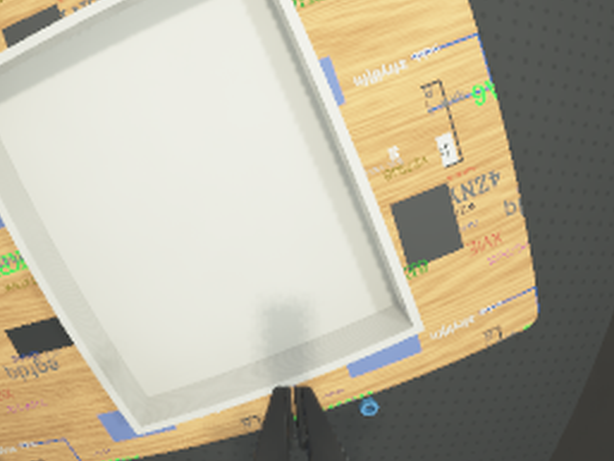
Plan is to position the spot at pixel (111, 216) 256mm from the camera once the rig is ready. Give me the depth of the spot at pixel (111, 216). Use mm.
329
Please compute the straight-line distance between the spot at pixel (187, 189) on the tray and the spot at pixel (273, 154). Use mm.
59
